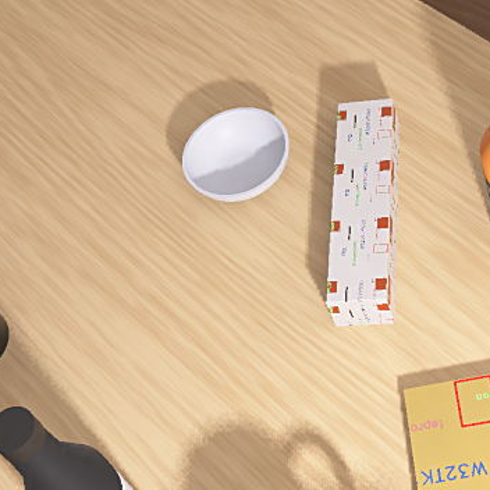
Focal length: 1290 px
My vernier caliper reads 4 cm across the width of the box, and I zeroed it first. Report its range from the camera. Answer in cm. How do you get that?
Real size = 4.0 cm (given)
Edges: (331, 211), (397, 213)
Apparent size = √((397 - 331)² + (213 - 211)²) = 66 px
Distance from the camera = focal length × real size / apparent size = 1290 × 4.0 / 66 = 78.2 cm
